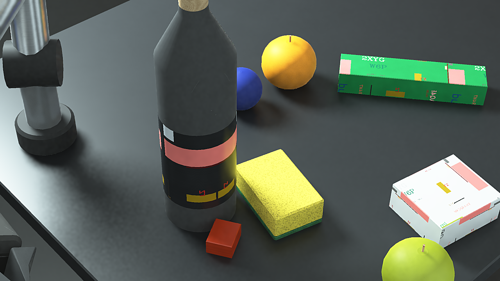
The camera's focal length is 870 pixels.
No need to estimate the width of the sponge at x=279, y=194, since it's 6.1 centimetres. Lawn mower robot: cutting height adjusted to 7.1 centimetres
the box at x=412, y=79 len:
16.6 centimetres.
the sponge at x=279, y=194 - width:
6.1 centimetres.
